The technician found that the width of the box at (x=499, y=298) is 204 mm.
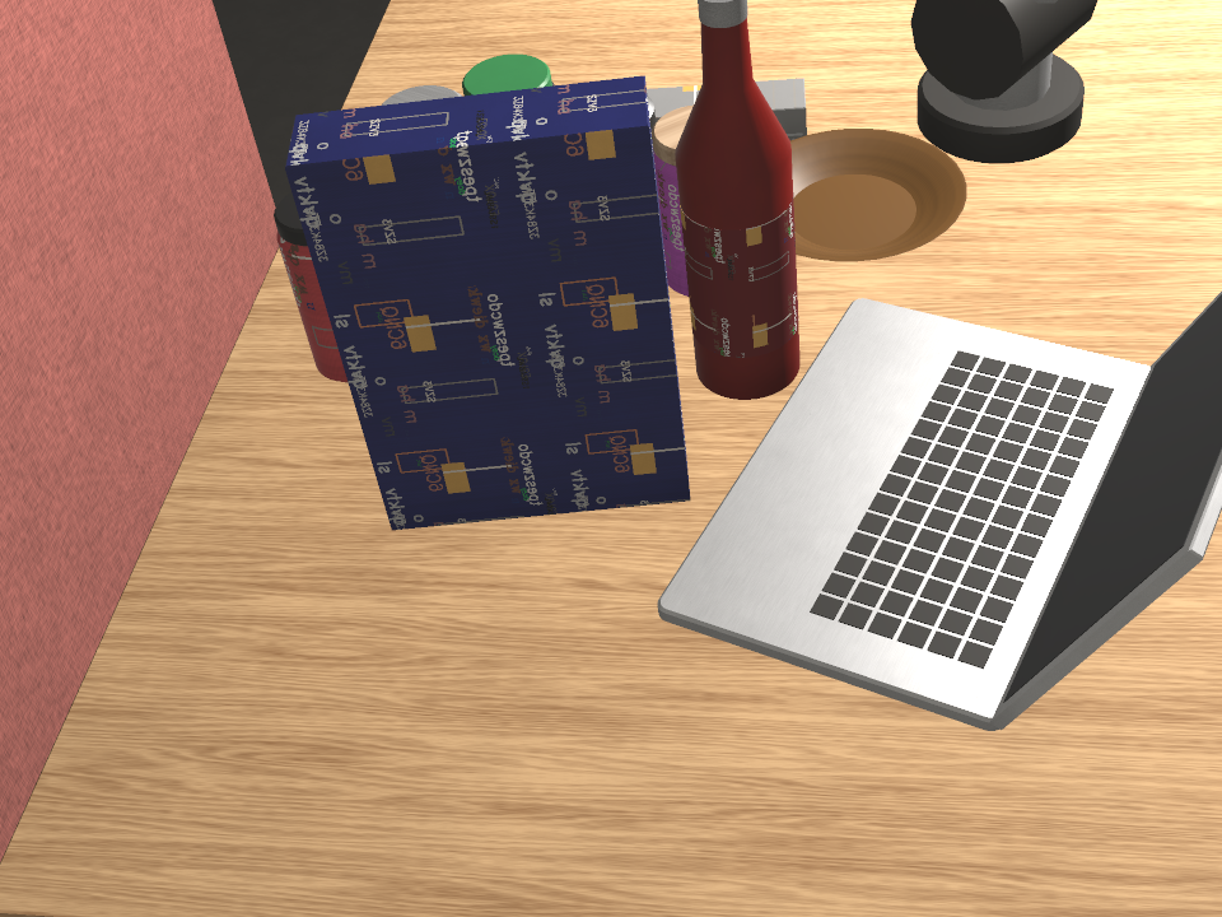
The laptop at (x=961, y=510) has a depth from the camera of 1068 mm.
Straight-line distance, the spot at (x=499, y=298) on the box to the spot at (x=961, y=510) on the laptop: 329 mm.
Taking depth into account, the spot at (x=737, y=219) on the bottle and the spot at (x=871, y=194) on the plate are 298 mm apart.
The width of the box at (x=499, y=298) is 204 mm.
